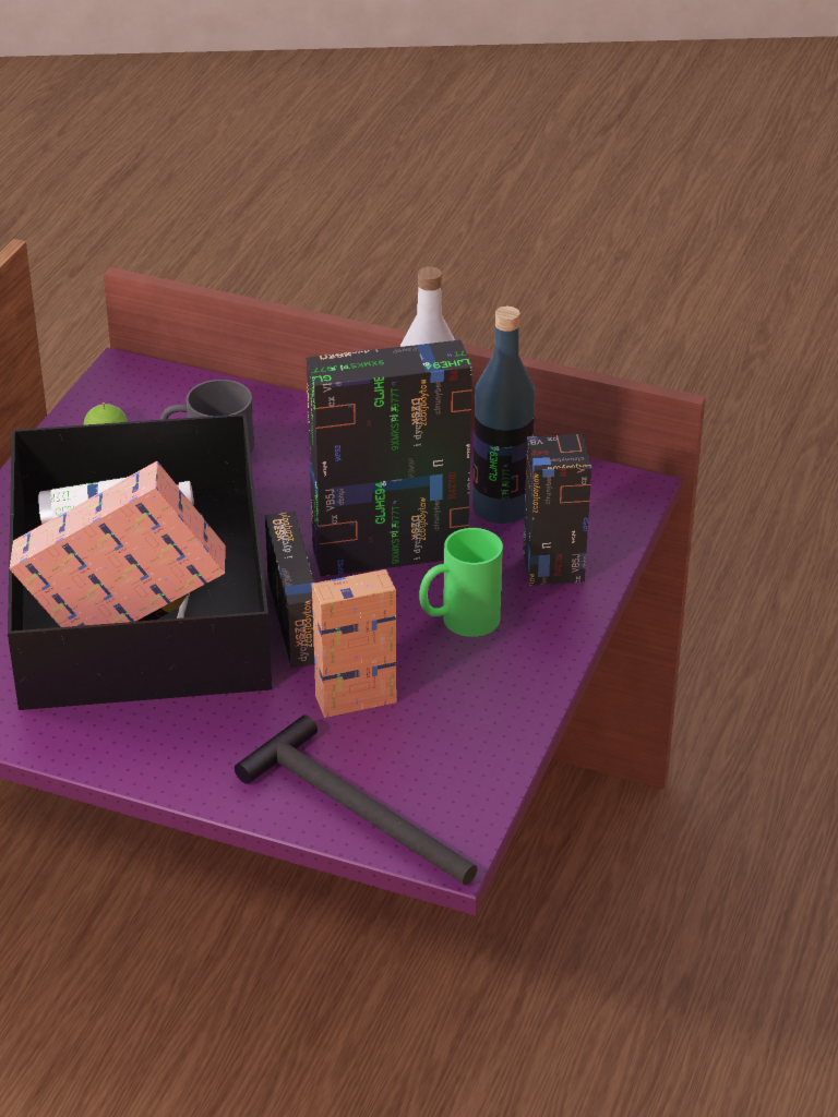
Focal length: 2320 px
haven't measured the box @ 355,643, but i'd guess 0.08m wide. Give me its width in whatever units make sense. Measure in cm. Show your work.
Distance from the camera: about 267.4 cm
Edges: (315, 644), (395, 642)
Apparent size = sqrt((395 - 315)^2 + (644 - 642)^2) = 80 px
Actual size = distance from the camera * apparent size / focal length = 267.4 * 80 / 2320 = 9.2 cm
